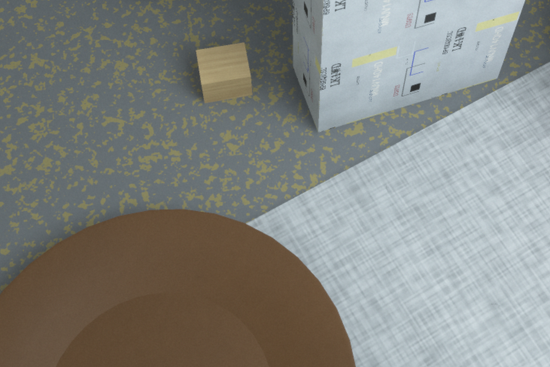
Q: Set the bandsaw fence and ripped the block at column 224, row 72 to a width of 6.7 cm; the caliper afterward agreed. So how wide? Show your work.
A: Physical span ~ 6.7 cm, as given
No estimate is needed, so the answer is 6.7 cm.
